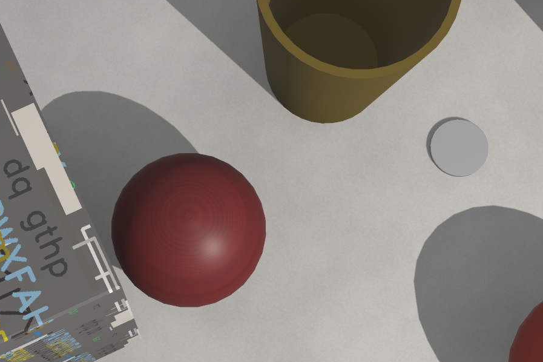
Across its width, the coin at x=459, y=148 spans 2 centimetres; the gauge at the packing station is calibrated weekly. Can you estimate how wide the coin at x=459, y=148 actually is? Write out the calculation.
True size = 2.0 cm (your figure)
Answer: 2.0 cm
